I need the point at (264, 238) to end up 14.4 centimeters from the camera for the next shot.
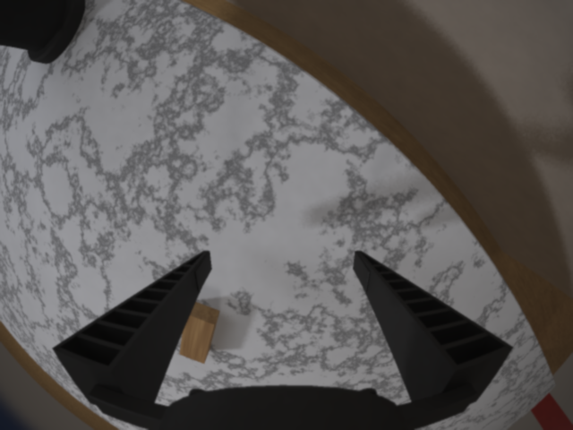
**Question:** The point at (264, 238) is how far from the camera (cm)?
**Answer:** Roughly 18.7 centimeters.

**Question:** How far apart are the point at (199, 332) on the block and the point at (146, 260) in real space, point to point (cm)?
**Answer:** Roughly 8 centimeters.

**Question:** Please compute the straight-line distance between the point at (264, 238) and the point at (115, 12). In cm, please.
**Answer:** Roughly 25.3 centimeters.

